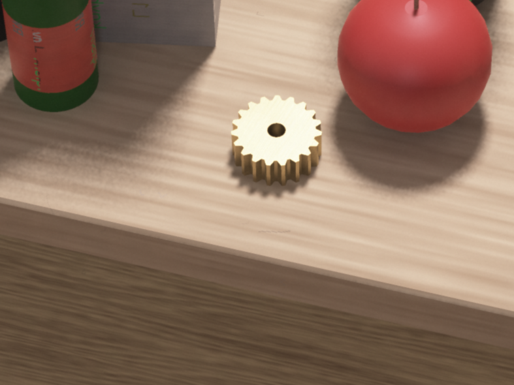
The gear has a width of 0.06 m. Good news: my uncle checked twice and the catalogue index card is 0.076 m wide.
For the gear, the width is 0.06 m.
